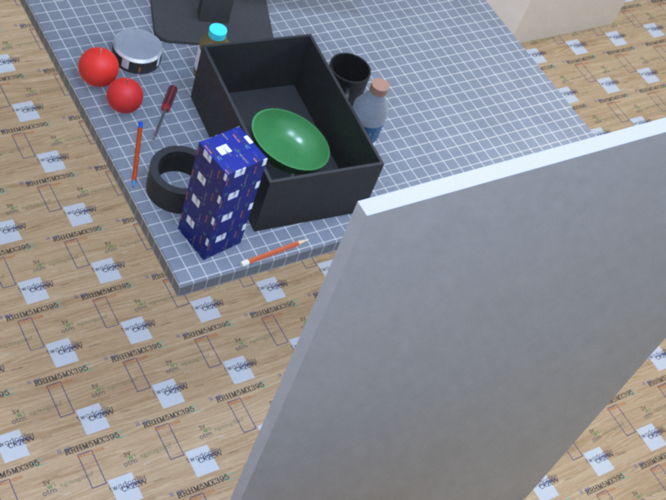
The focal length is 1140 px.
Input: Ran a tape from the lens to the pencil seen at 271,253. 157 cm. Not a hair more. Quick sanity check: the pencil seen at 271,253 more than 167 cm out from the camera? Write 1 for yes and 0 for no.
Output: 0
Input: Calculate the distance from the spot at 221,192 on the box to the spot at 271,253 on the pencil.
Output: I get 17 cm.
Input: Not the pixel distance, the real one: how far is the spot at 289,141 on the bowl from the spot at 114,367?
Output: I get 81 cm.
